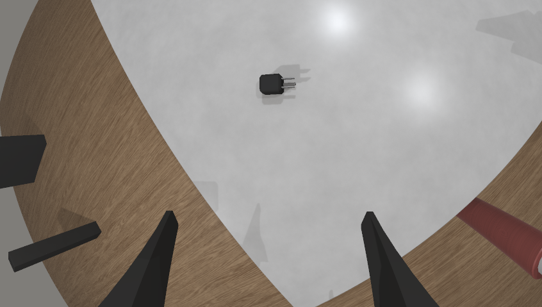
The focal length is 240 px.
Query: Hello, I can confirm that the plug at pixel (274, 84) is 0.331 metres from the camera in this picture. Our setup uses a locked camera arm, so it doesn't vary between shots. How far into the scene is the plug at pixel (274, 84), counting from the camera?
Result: 0.331 metres
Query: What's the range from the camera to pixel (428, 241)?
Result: about 1.139 metres
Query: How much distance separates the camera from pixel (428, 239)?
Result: about 1.139 metres
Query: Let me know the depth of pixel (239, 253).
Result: about 1.441 metres
